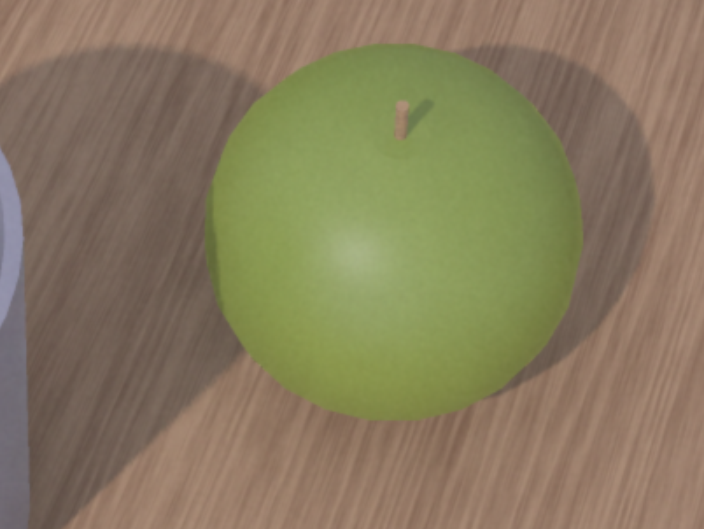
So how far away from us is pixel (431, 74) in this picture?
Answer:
39.1 cm.
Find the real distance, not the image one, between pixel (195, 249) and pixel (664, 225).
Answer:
11.1 cm.
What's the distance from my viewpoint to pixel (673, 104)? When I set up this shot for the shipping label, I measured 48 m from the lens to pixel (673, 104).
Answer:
Roughly 47.6 cm. The 48 m figure must have the wrong number or unit.
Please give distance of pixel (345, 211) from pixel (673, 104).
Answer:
13.2 cm.
